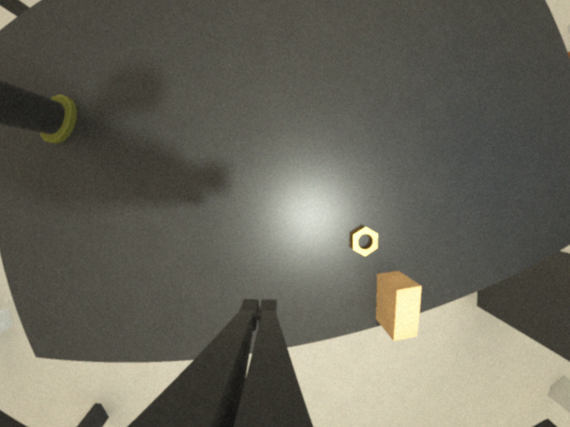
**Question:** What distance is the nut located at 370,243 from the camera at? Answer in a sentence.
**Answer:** The nut located at 370,243 sits about 16.6in away.

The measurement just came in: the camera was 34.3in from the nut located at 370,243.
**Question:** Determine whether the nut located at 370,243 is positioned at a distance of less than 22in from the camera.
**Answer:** no

